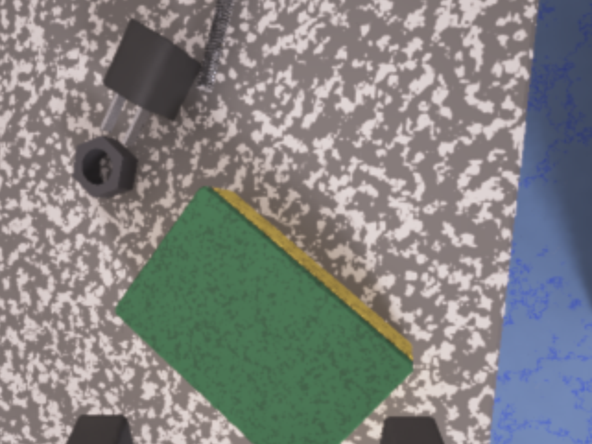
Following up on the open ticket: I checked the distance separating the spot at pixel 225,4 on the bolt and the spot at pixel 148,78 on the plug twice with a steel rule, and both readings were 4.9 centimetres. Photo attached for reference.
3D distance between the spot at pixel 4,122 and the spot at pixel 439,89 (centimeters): 21.8
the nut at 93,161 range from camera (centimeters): 22.7
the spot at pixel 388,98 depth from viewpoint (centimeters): 20.3
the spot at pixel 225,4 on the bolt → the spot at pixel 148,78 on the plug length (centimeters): 4.9
